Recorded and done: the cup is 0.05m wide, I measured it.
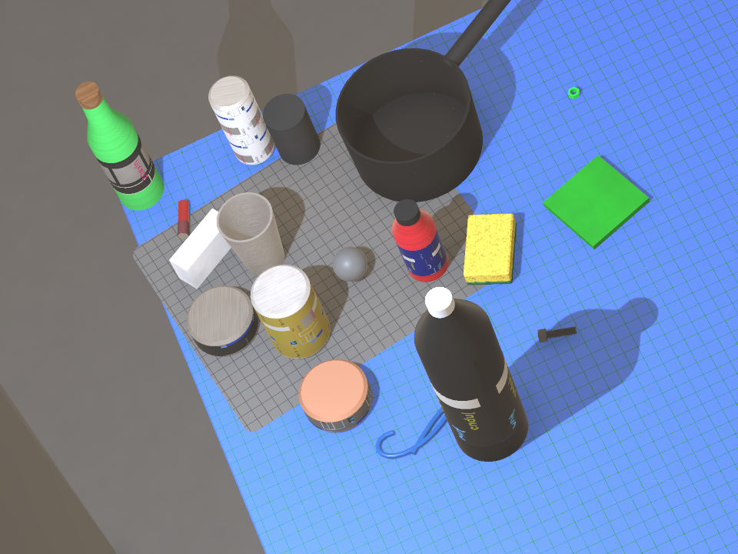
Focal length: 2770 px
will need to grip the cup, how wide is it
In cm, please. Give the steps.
Real span ≈ 5.0 cm (your figure)
So the width is 5.0 cm.
